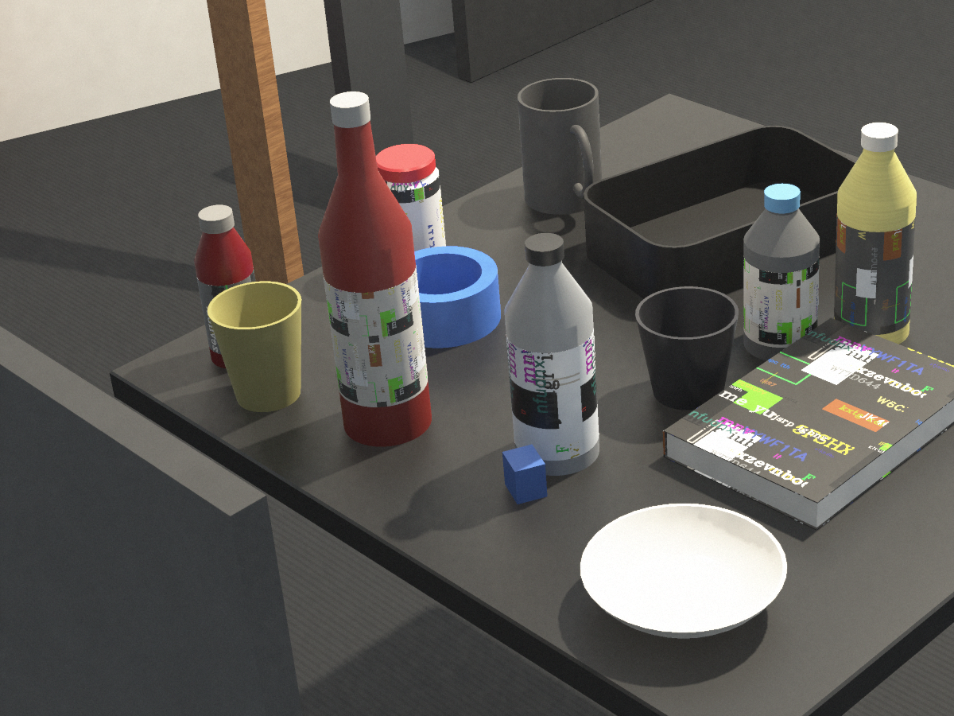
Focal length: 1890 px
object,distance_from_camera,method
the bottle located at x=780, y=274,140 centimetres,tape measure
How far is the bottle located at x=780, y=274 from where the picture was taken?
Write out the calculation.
Distance: about 140.0 cm (your figure)
So the depth is 140.0 cm.
